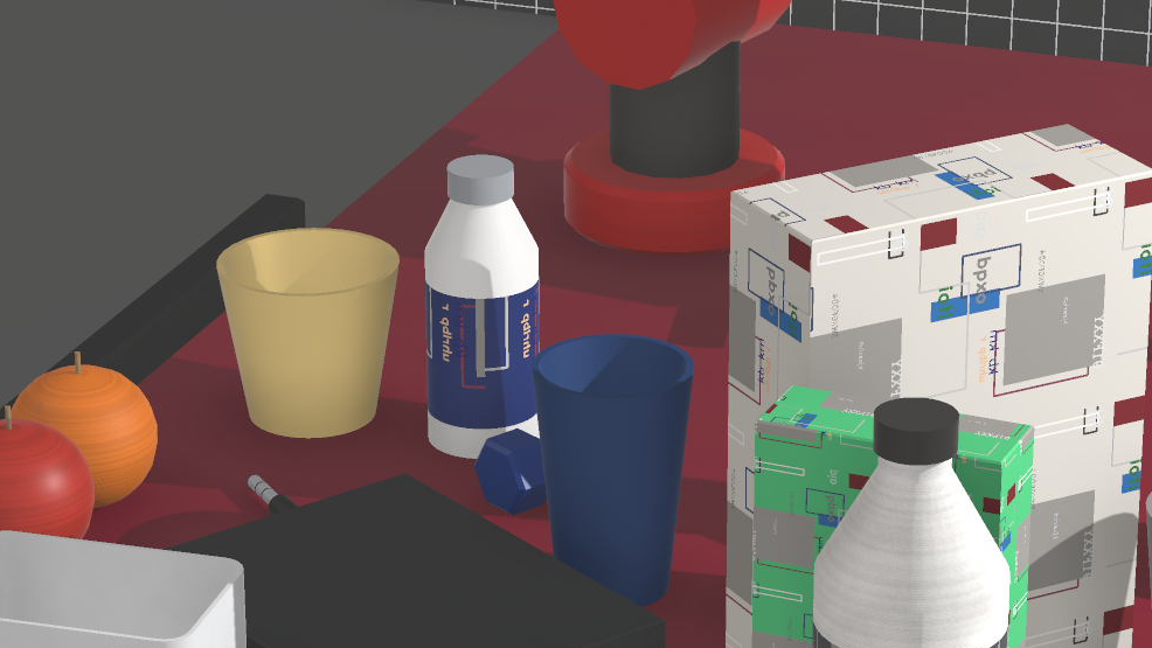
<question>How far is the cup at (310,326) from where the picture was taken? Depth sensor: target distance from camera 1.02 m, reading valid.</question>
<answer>Measured from the camera, the cup at (310,326) is 1.02 m away.</answer>
